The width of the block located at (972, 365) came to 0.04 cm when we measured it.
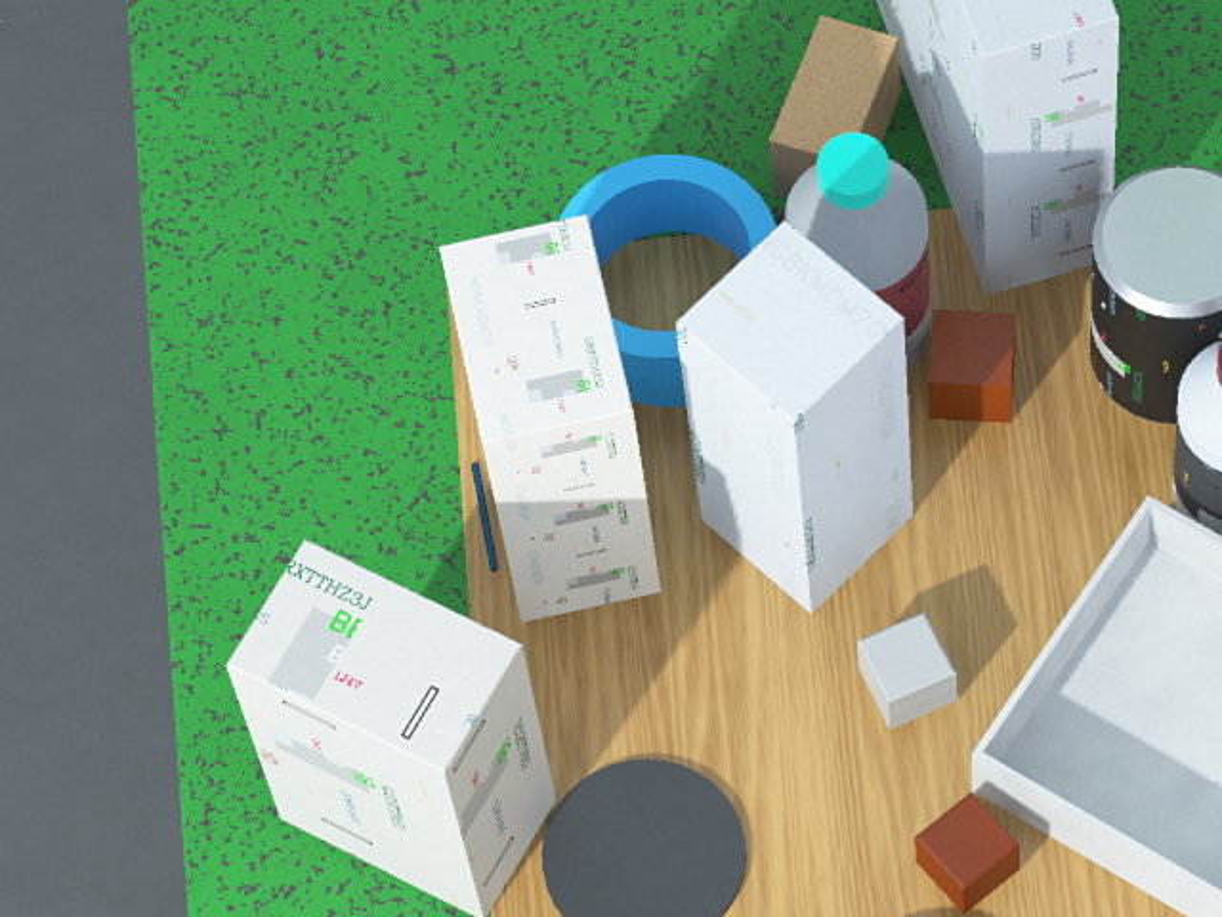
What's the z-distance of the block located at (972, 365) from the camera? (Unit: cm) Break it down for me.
0.04 cm can't be right, so I'll go by the picture.
True span ≈ 3.6 cm
Edge pixels: (931, 364), (1013, 367)
Span in the image = √((1013 − 931)² + (367 − 364)²) = 82 px
Focal length ≈ 5030 px
Distance from the camera = focal length × true span / span in the image = 5030 × 3.6 / 82 = 220.8 cm
